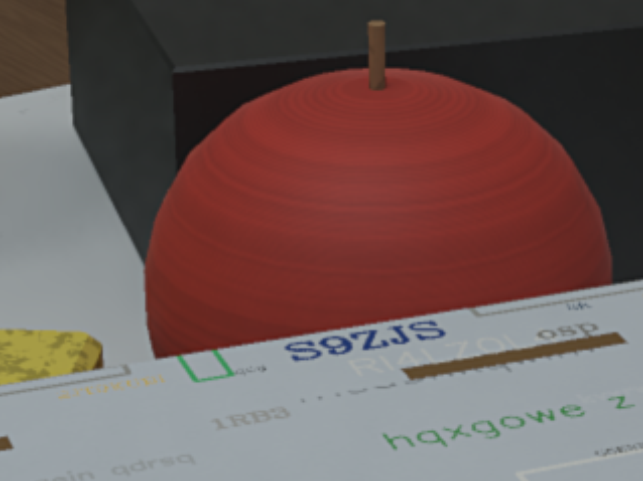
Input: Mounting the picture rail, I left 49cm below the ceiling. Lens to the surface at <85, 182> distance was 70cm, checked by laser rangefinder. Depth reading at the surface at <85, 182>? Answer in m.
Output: 0.7 m
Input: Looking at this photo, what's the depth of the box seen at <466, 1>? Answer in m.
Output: 0.614 m
